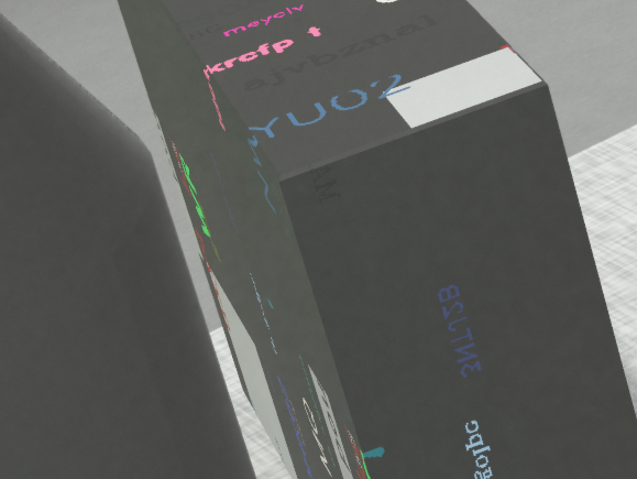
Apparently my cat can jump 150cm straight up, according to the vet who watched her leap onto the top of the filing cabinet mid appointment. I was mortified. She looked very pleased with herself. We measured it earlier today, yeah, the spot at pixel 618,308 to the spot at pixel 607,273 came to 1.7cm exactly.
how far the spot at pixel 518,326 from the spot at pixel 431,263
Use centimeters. 1.8
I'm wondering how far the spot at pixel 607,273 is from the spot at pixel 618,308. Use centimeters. 1.7
